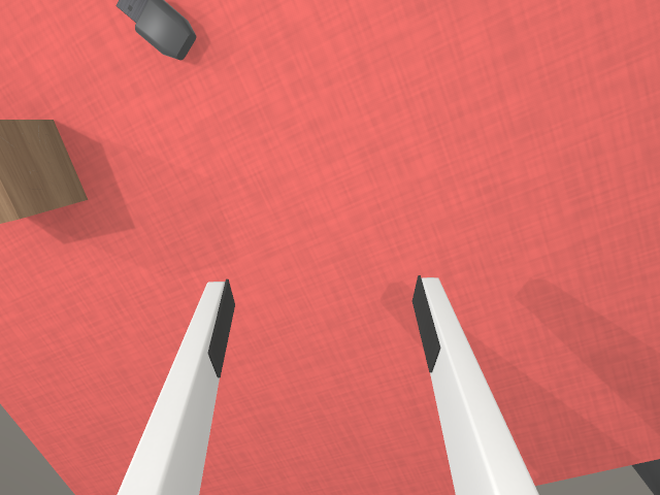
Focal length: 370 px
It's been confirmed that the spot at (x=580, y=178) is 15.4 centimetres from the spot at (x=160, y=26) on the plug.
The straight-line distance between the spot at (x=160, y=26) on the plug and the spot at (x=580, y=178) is 15.4 centimetres.
